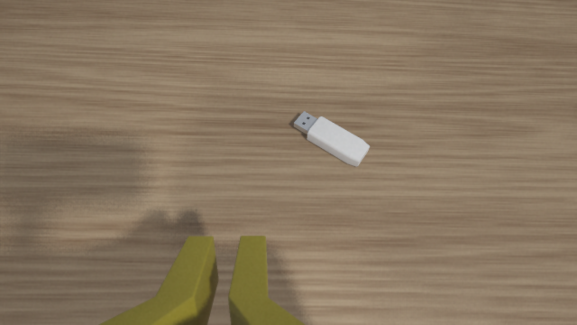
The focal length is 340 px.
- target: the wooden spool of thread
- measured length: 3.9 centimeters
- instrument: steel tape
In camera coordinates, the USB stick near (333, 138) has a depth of 21 centimeters.
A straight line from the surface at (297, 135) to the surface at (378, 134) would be 5 centimeters long.
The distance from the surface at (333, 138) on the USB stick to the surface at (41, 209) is 17 centimeters.
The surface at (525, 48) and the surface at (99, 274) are 34 centimeters apart.
